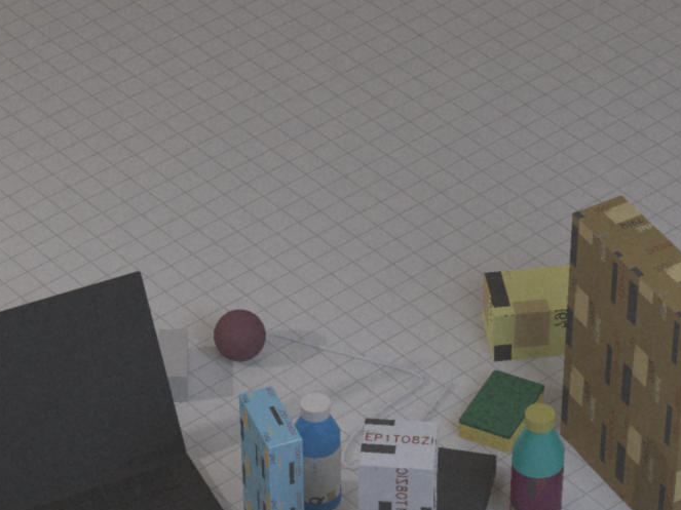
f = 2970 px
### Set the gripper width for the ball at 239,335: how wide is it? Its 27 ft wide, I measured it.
It looks closer to 0.2 ft, so I'd double-check that 27 ft.

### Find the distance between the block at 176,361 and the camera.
10.4 ft

